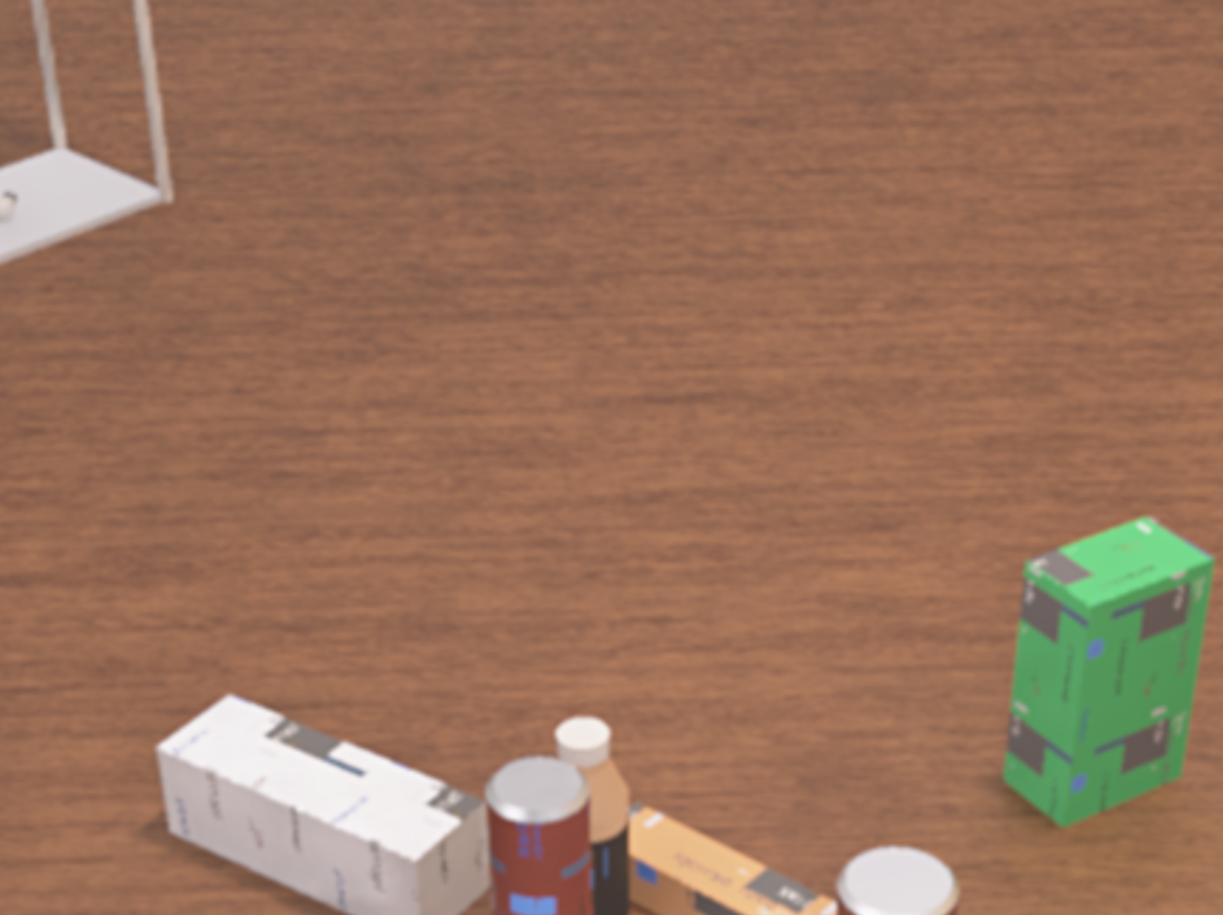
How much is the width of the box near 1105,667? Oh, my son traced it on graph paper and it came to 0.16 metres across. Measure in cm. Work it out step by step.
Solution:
Physical size = 16.0 cm (from the question)
There's nothing to calculate: the width is 16.0 cm.
